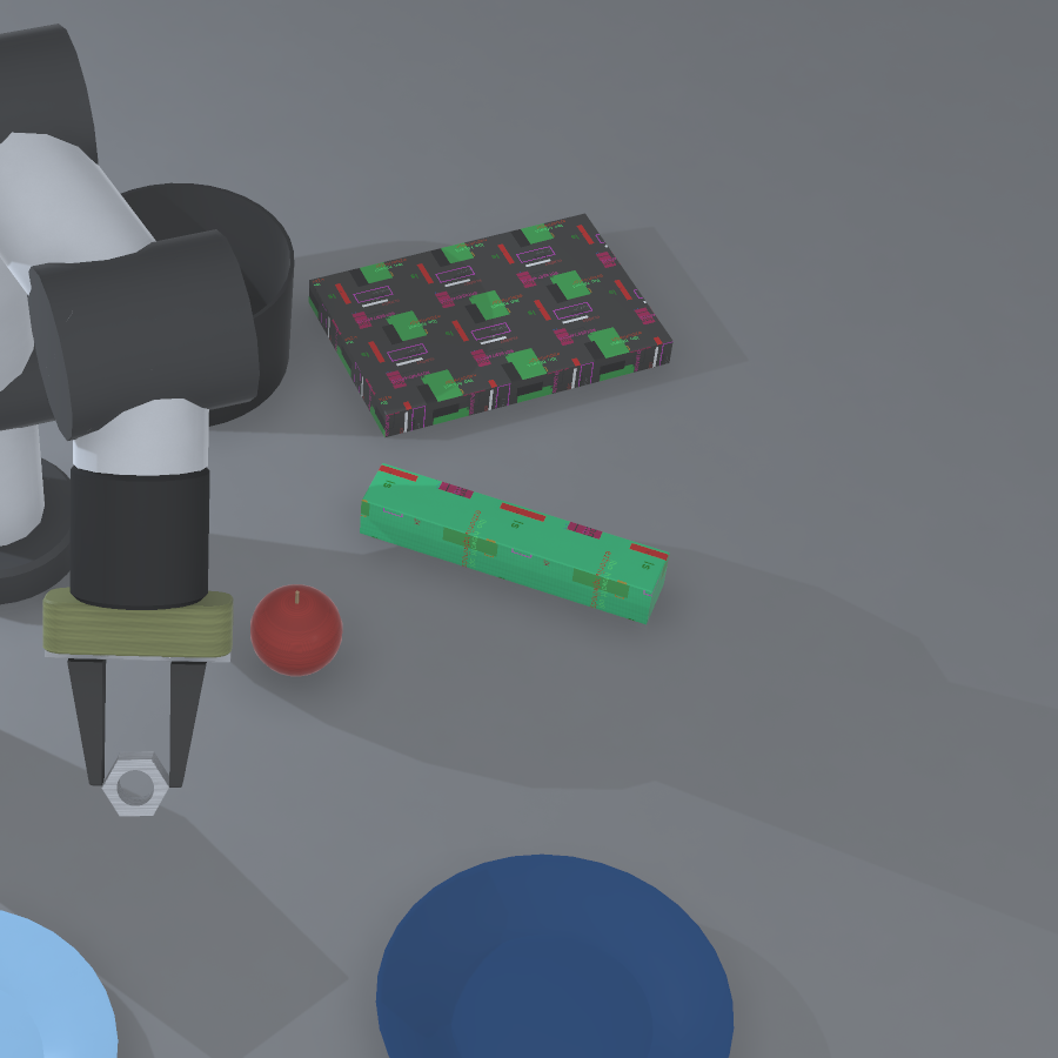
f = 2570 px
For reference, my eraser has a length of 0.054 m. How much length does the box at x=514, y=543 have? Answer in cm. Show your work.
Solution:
Distance ≈ 178.0 cm
Endpoints: (364, 496), (661, 589)
Span in the image = sqrt((661 - 364)^2 + (589 - 496)^2) = 311 px
Actual span = distance * span in the image / focal length = 178.0 * 311 / 2570 = 21.5 cm
